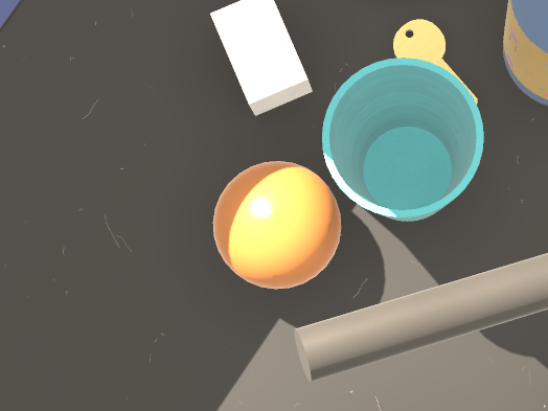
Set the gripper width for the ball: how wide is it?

5.5 centimetres

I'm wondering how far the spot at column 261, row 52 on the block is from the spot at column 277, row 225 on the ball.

8.5 centimetres

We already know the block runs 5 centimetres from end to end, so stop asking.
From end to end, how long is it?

5 centimetres

